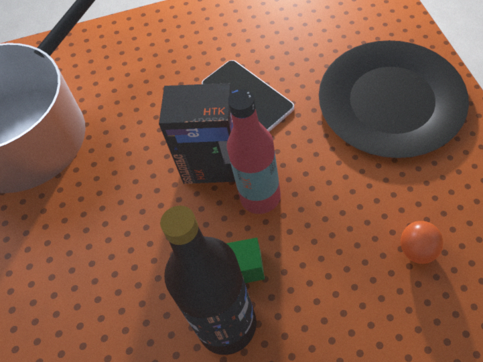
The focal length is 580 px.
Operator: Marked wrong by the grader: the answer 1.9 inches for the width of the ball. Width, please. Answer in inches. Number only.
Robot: 2.2
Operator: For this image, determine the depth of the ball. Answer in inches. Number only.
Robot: 29.9
